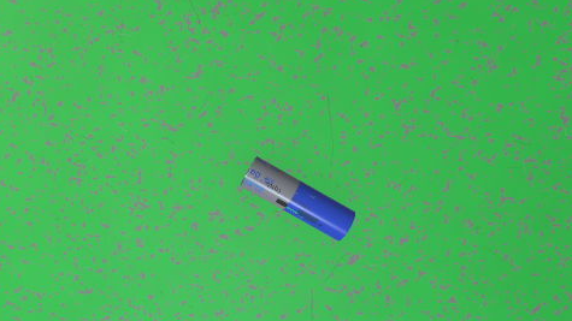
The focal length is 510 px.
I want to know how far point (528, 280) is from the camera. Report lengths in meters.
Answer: About 0.332 metres.
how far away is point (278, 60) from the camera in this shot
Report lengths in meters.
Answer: Roughly 0.309 metres.
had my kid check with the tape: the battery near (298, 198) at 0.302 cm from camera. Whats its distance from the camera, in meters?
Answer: It looks closer to 0.302 metres, so I'd double-check that 0.302 cm.
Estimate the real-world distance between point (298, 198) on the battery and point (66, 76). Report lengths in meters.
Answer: About 0.163 metres, straight-line.
